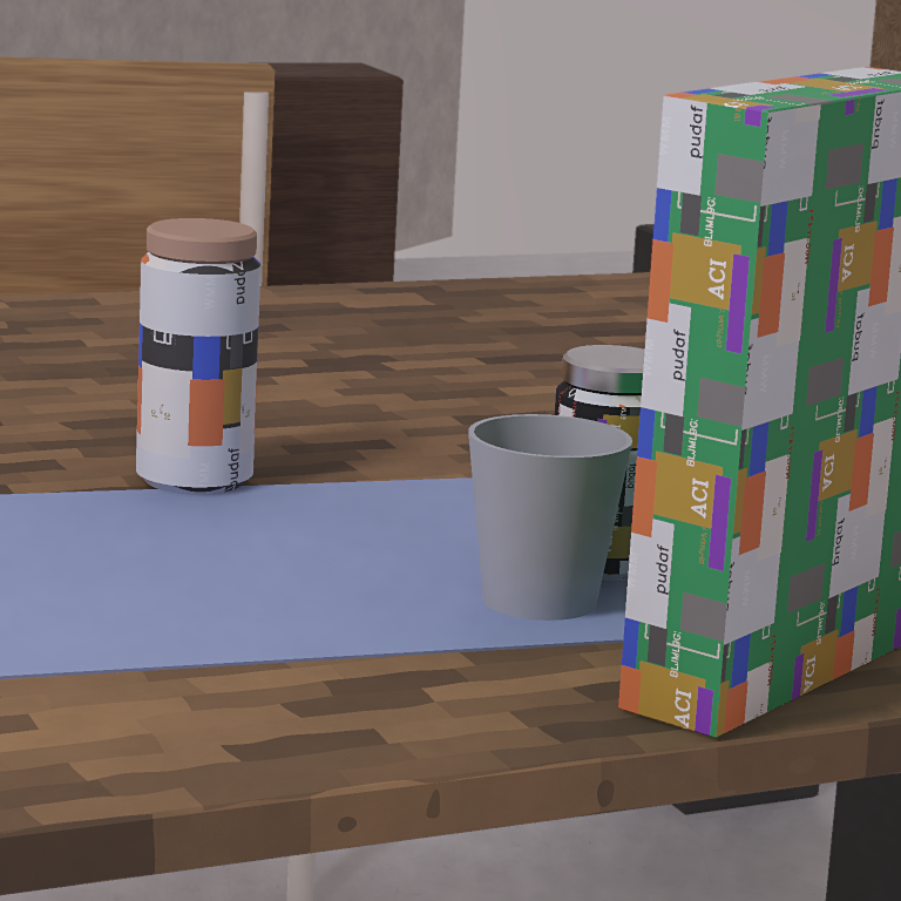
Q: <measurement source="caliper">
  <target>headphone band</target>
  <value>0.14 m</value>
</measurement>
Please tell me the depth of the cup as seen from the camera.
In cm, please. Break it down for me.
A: Real size ≈ 7.1 cm
Edges: (476, 517), (615, 517)
Size in the image = 615 - 476 = 139 px
Focal length ≈ 2790 px
Distance = focal length * real size / size in the image = 2790 * 7.1 / 139 = 142.5 cm
